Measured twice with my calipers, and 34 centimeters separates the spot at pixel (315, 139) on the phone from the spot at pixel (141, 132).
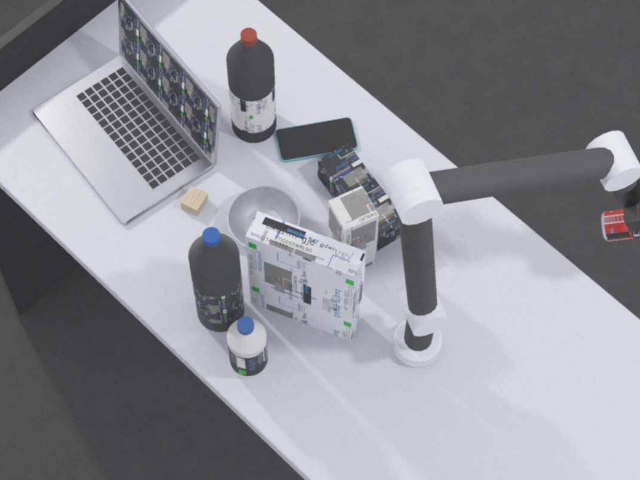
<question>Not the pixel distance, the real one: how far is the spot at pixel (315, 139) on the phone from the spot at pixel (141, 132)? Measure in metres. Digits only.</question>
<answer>0.34</answer>
